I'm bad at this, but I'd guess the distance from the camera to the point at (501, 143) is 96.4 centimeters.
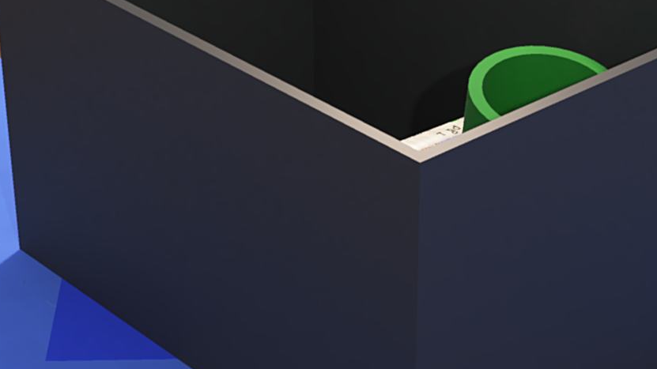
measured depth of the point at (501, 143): 95.2 centimeters
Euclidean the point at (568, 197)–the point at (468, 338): 9.3 centimeters
